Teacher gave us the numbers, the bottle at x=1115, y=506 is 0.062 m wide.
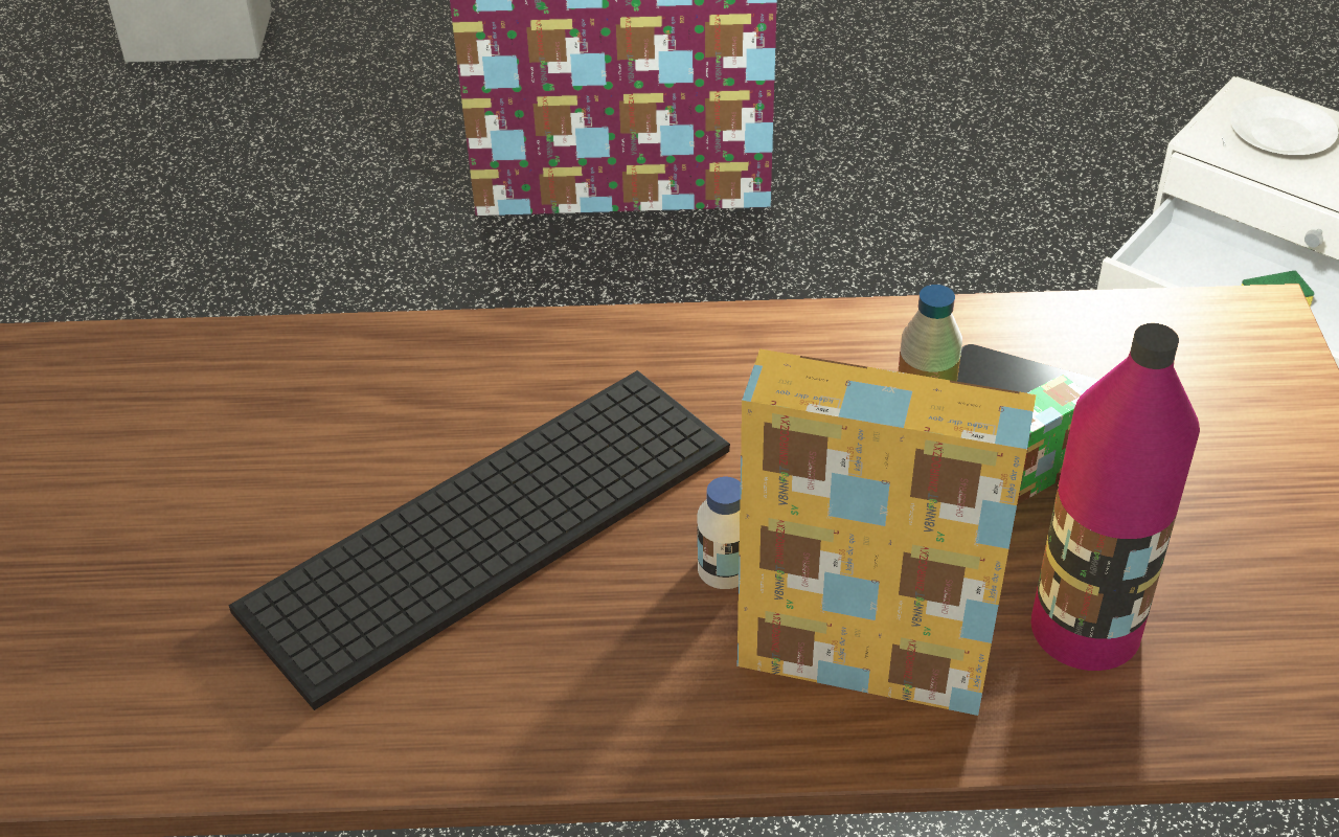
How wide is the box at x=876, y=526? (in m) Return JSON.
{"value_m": 0.138}

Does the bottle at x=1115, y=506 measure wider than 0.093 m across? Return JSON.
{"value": false}

